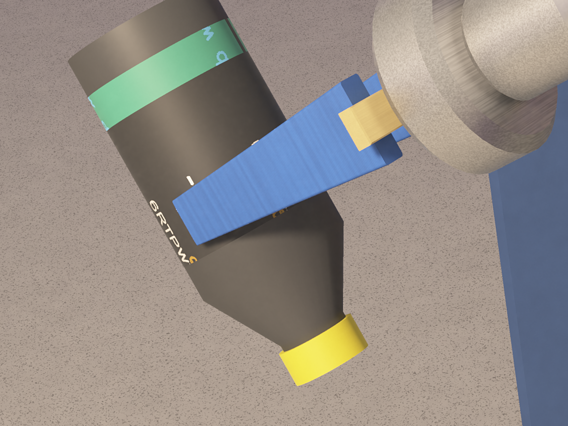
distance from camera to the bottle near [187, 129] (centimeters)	78.8
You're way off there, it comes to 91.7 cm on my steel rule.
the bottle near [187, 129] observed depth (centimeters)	91.7
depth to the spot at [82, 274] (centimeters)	356.1
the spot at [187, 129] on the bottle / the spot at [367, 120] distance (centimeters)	10.5
